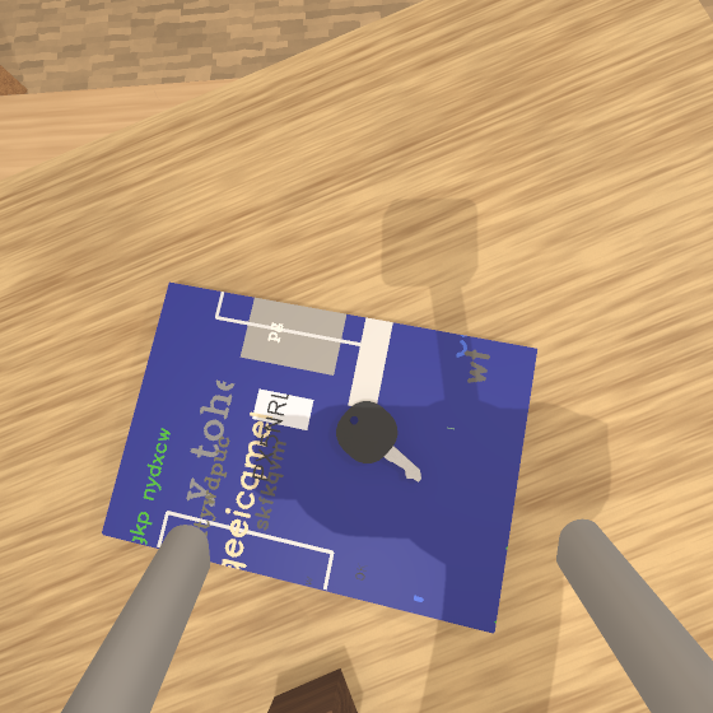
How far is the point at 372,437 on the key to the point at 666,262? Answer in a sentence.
From the point at 372,437 on the key to the point at 666,262 it is 169 mm.
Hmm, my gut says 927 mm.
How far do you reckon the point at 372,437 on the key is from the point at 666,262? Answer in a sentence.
A string stretched from the point at 372,437 on the key to the point at 666,262 would measure 169 mm.
